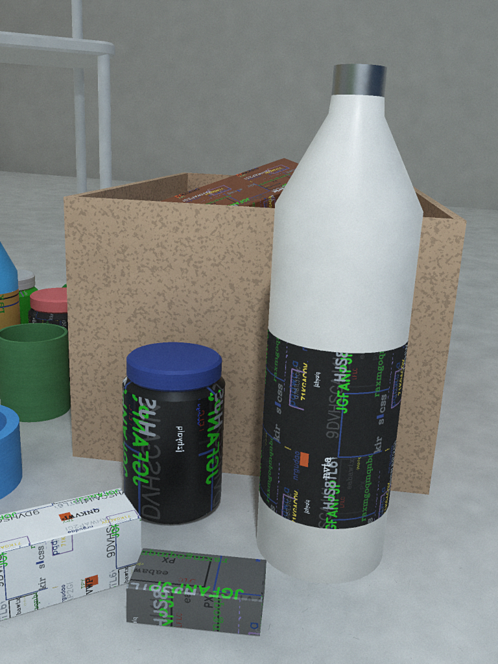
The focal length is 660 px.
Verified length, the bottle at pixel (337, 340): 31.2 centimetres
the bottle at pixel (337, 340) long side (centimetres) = 31.2
